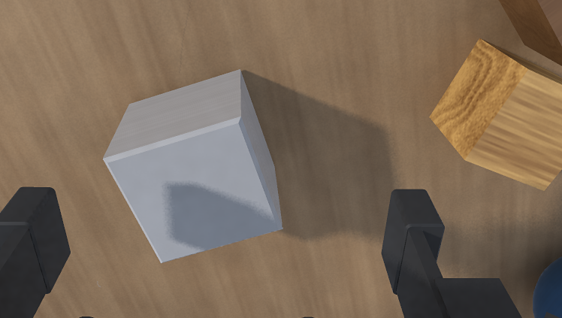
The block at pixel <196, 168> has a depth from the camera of 149 mm.
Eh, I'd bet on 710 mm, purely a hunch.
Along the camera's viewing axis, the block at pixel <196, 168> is 149 mm out.
